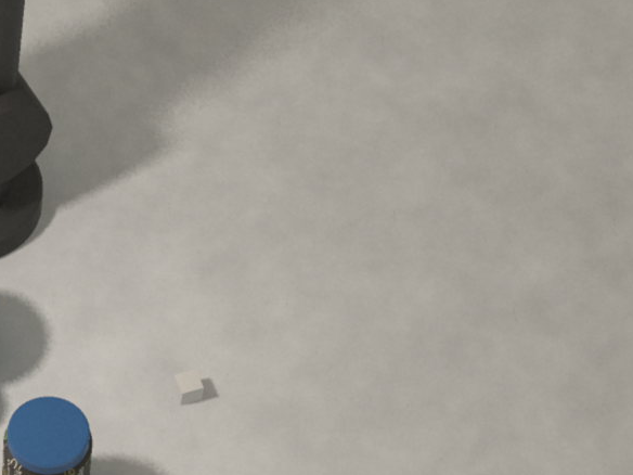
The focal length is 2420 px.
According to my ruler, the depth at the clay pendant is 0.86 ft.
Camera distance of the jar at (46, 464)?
Roughly 6.7 ft.
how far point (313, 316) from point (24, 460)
Roughly 1.2 ft.
